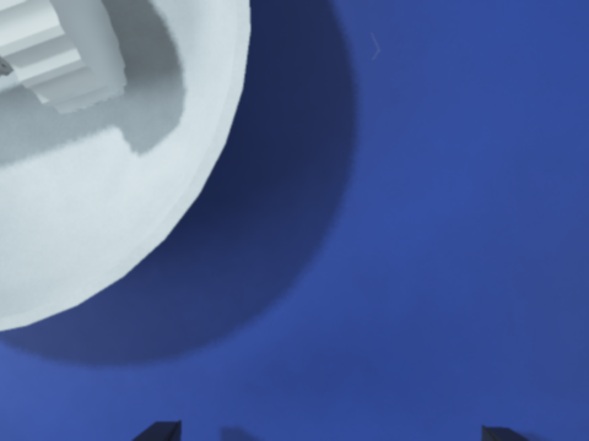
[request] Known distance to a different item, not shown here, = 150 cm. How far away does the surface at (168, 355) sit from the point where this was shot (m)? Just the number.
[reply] 0.169
